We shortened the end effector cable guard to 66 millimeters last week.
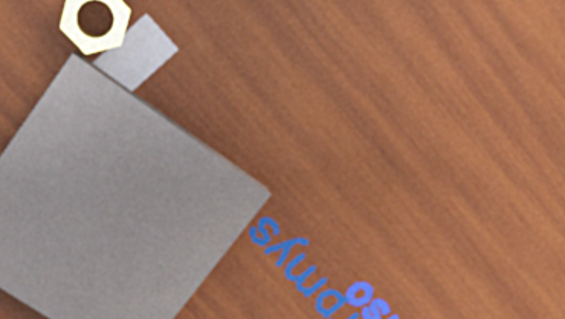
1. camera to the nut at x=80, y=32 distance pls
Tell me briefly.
Around 224 millimeters.
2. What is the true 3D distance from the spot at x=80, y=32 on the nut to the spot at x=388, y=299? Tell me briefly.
Straight line: 122 millimeters.
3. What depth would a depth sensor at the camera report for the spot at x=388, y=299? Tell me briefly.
Depth: 267 millimeters.
